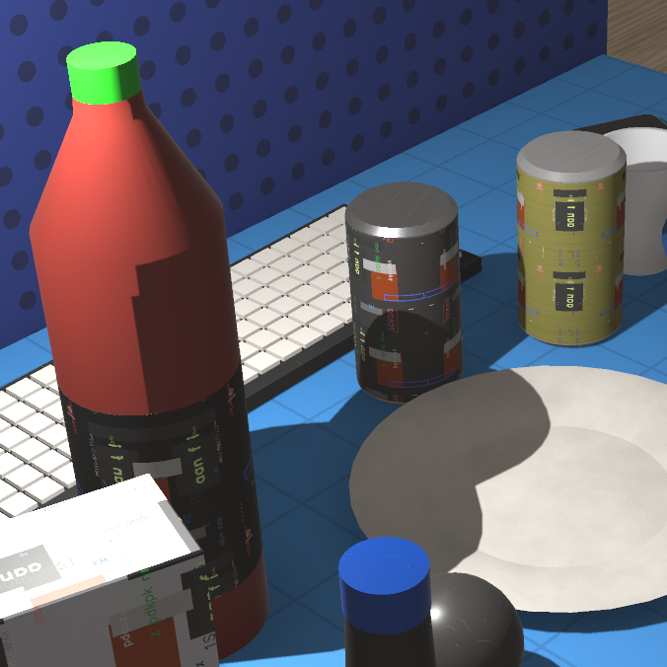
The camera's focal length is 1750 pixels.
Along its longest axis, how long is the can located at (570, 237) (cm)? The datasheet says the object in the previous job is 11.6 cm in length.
13.3 cm.
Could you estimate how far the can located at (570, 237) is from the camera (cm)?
105.4 cm.
